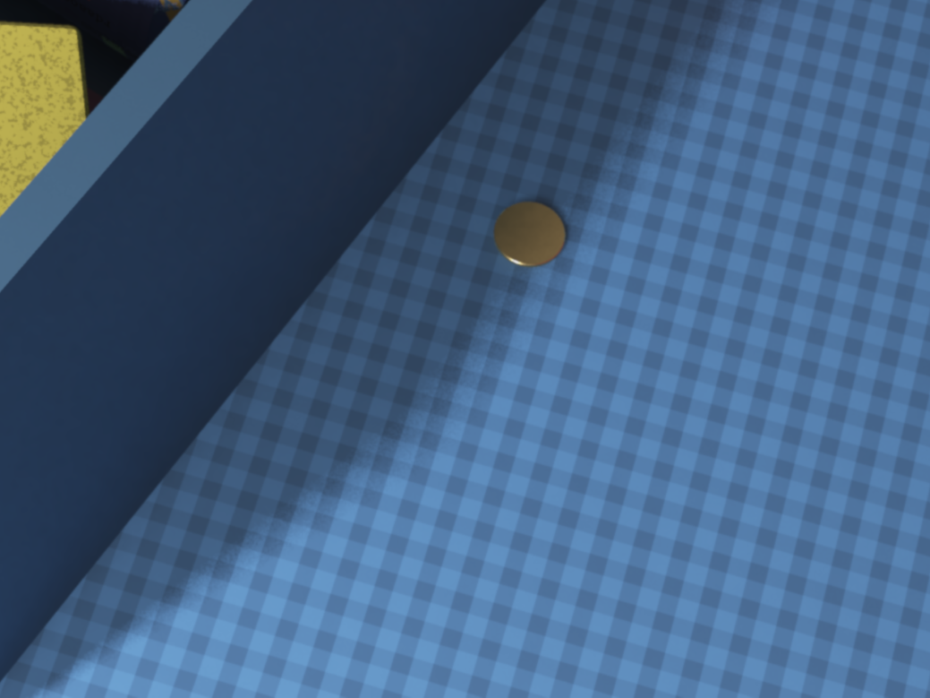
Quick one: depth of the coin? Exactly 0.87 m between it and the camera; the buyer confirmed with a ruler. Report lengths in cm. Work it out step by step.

Depth ≈ 87.0 cm, as given
So the depth is 87.0 cm.
